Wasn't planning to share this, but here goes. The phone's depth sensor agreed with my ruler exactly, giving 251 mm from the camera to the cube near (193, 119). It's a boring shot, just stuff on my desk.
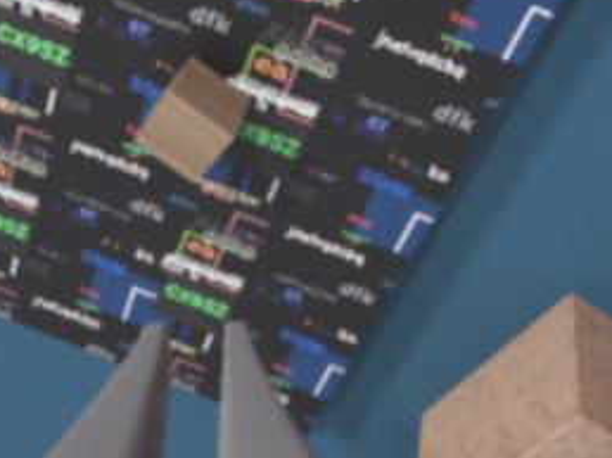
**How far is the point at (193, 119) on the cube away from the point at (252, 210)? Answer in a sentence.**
I get 48 mm.

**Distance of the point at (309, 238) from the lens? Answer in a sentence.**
The camera is 294 mm from the point at (309, 238).

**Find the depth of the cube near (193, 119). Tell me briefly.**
251 mm, as you mentioned.

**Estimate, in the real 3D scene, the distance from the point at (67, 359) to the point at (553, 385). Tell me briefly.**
Straight line: 181 mm.

